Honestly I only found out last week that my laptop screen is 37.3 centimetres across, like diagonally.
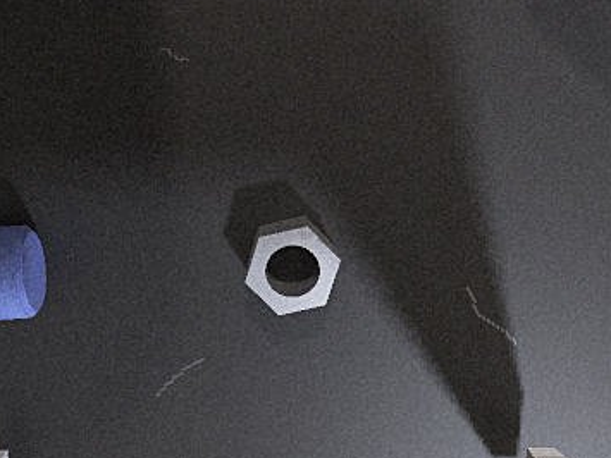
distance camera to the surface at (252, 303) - 13.2 centimetres.
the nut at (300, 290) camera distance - 12.7 centimetres.
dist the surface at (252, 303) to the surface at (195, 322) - 1 centimetre.
